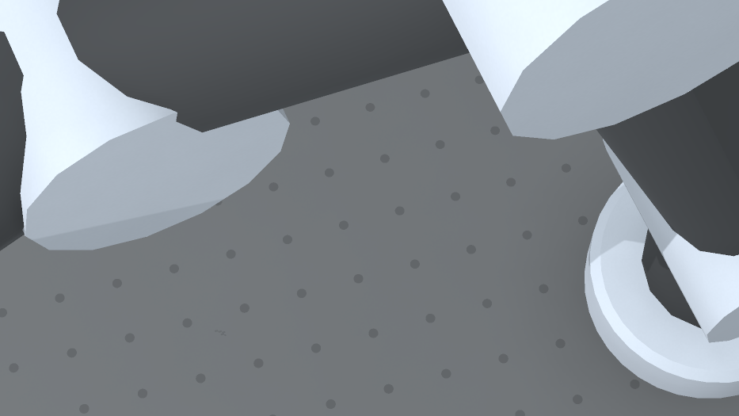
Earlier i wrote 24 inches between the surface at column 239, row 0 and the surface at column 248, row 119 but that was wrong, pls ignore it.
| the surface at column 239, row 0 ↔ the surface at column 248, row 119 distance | 2.9 inches |
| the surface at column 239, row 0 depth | 17.2 inches |
